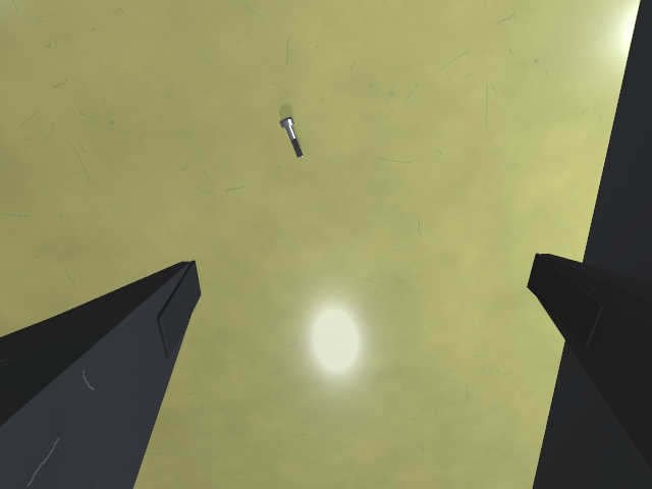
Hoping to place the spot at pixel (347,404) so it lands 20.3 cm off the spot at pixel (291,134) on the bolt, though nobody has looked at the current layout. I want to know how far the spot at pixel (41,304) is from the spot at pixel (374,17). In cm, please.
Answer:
roughly 28.2 cm
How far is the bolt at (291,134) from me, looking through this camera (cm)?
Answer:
roughly 21.2 cm
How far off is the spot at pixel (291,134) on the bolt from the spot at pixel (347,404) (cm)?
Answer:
roughly 23.4 cm
